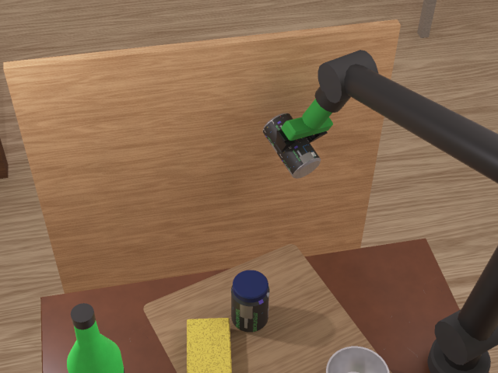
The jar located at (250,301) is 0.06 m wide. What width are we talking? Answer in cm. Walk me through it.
True size ≈ 6.0 cm (given)
Answer: 6.0 cm
